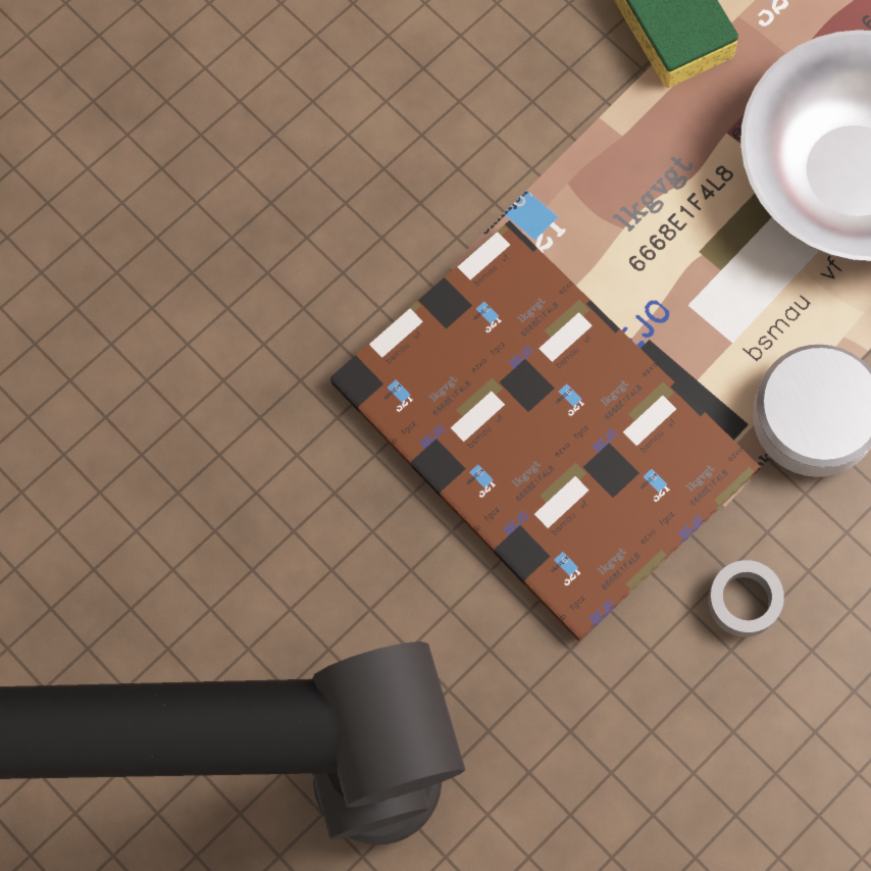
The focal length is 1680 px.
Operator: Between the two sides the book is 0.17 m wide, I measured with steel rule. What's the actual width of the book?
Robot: 0.17 m
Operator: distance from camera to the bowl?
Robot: 1.213 m
